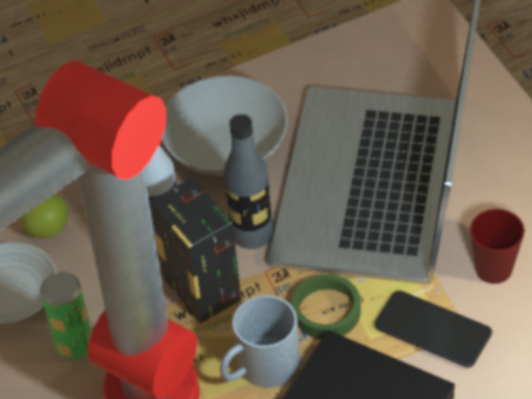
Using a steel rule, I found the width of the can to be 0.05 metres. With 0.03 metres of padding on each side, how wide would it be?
0.11 metres.
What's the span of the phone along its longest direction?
Around 0.14 metres.
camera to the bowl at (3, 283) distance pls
Around 2.32 metres.
